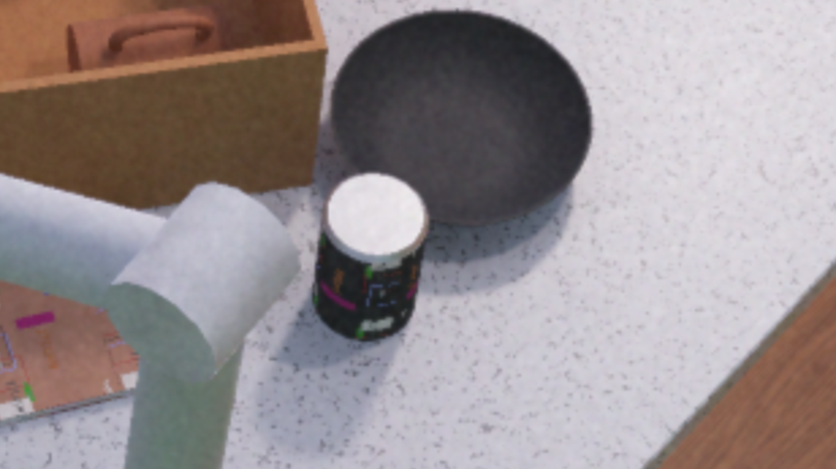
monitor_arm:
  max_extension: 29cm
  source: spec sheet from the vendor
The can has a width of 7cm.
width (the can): 7cm
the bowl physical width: 18cm
